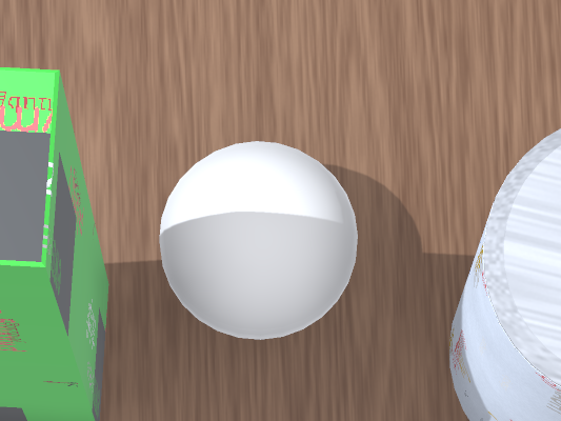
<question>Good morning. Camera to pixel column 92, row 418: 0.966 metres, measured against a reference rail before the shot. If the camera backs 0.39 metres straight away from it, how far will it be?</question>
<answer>1.356 metres</answer>
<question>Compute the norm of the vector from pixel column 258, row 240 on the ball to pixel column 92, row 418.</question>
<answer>0.084 metres</answer>
